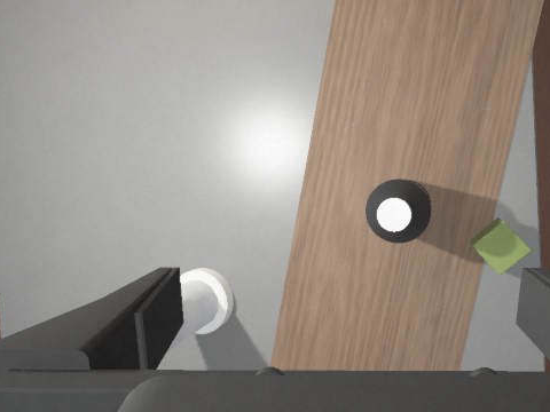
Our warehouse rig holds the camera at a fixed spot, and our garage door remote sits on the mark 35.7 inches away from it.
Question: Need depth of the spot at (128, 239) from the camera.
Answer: The camera sees the spot at (128, 239) at a depth of 26.3 inches.

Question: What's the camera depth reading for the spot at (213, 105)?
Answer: The spot at (213, 105) has a depth from the camera of 23.9 inches.

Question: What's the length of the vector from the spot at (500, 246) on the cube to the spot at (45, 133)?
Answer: Going straight from the spot at (500, 246) on the cube to the spot at (45, 133) covers 26.6 inches.

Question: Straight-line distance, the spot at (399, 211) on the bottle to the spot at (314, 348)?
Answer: As the crow flies, the spot at (399, 211) on the bottle to the spot at (314, 348) is 10.9 inches.

